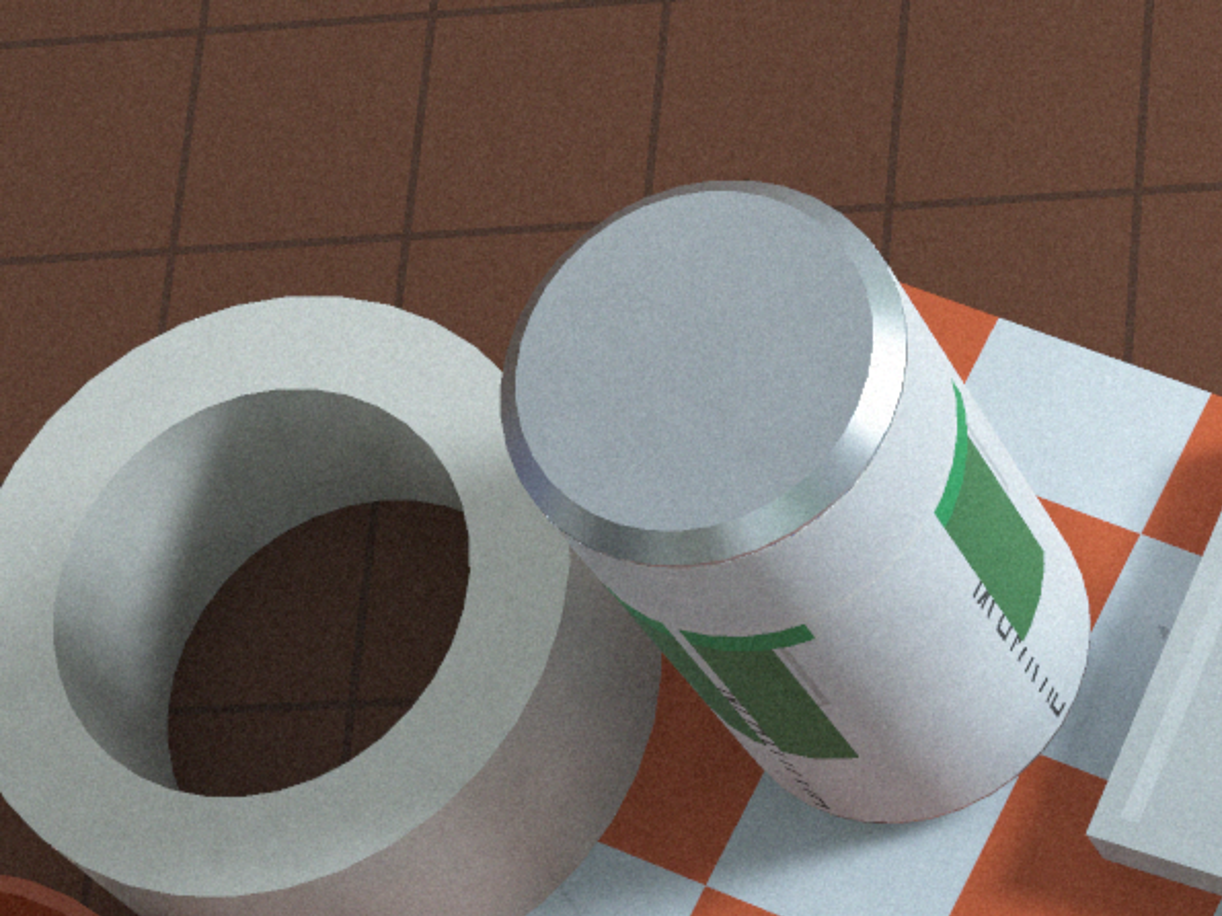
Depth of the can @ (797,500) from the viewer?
Roughly 79.6 centimetres.

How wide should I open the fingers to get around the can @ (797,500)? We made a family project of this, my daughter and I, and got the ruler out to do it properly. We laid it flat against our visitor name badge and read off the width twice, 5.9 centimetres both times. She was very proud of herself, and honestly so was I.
Roughly 6.4 centimetres.

